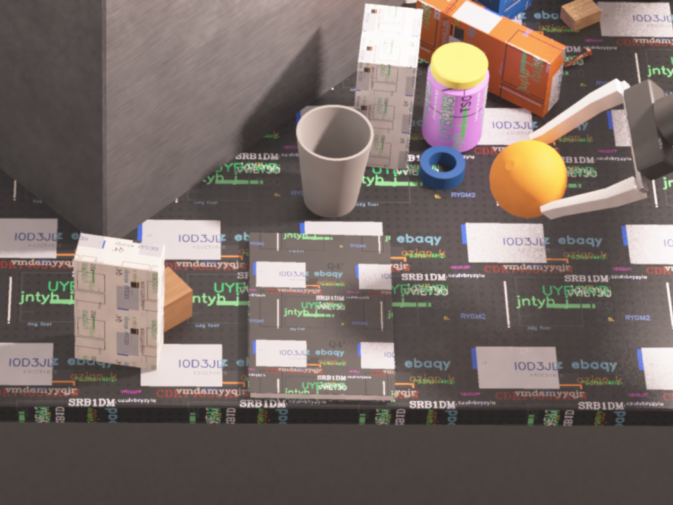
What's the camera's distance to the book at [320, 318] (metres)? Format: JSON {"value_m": 3.47}
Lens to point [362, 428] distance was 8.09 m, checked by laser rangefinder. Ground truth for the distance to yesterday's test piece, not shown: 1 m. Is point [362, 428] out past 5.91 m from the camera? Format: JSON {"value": true}
